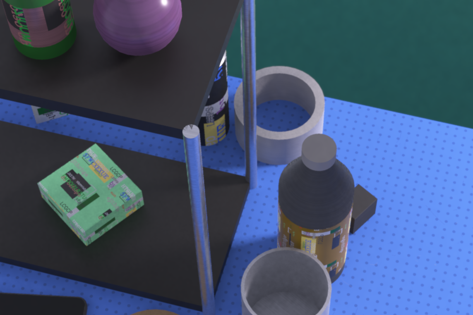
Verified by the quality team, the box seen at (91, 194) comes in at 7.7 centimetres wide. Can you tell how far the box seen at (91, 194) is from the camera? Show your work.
True size ≈ 7.7 cm, as given
Edges: (59, 216), (122, 171)
Apparent size = √((122 − 59)² + (216 − 171)²) = 77 px
Focal length ≈ 1120 px
Distance = focal length × true size / apparent size = 1120 × 7.7 / 77 = 112.0 cm
